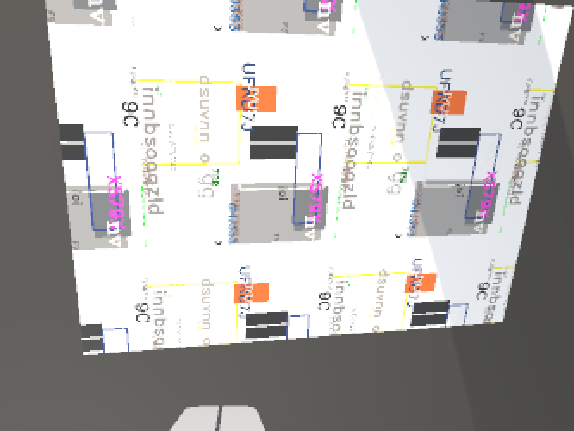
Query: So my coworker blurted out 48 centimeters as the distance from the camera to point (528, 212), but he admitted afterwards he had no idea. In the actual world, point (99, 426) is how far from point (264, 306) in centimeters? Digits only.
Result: 13.7
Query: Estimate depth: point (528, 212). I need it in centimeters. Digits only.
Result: 37.8
